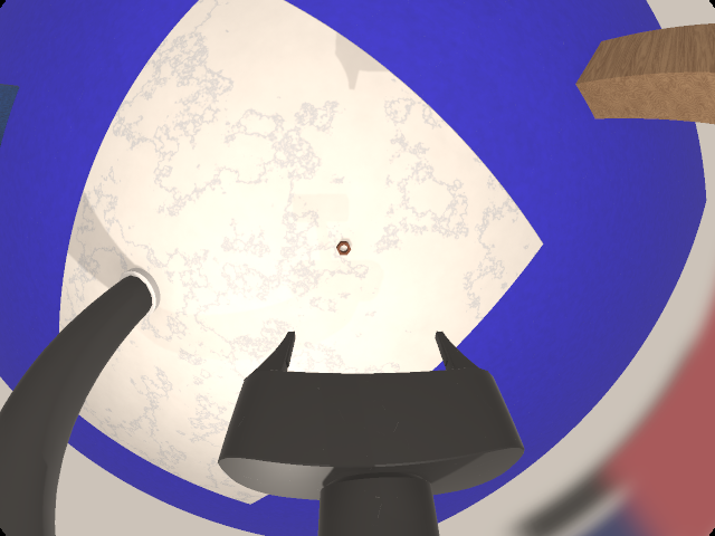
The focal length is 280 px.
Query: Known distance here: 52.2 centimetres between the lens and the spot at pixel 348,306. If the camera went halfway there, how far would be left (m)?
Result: 0.261 m
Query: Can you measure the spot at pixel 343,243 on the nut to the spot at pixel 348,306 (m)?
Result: 0.127 m
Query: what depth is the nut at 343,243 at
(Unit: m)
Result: 0.466 m
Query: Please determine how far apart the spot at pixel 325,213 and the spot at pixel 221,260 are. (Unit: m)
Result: 0.207 m
